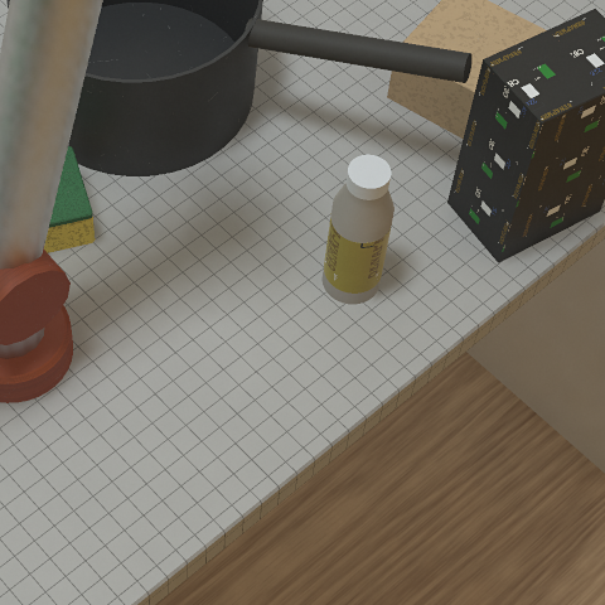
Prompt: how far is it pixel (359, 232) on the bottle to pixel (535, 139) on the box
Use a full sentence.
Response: The vector from pixel (359, 232) on the bottle to pixel (535, 139) on the box has a length of 13.6 cm.

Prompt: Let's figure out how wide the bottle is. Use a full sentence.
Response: For the bottle, the width is 4.3 cm.

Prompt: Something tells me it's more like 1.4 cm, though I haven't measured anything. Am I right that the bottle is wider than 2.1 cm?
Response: yes

